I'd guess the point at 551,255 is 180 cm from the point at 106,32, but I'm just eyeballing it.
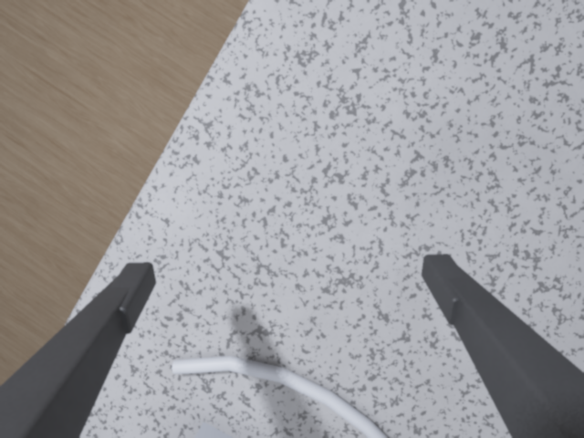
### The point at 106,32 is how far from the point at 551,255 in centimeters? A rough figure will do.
105 cm.

